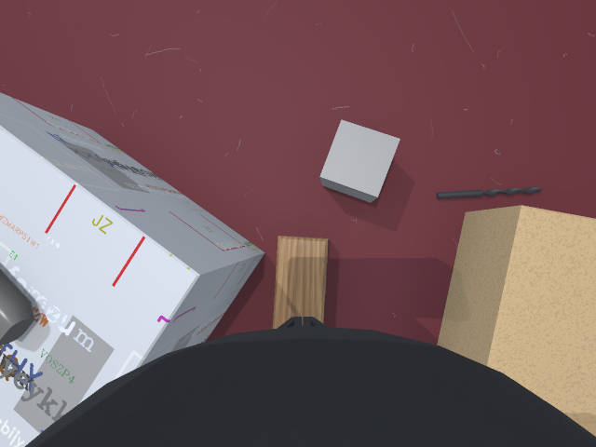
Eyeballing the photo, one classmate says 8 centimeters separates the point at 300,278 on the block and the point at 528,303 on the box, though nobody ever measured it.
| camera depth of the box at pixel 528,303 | 13 centimeters |
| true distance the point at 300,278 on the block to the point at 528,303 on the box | 11 centimeters |
